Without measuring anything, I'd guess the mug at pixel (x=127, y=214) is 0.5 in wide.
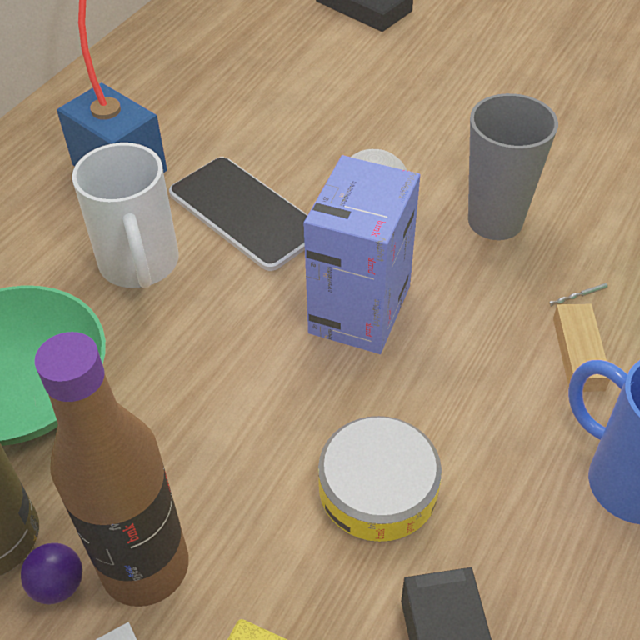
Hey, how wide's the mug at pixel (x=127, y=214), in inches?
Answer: 2.7 in
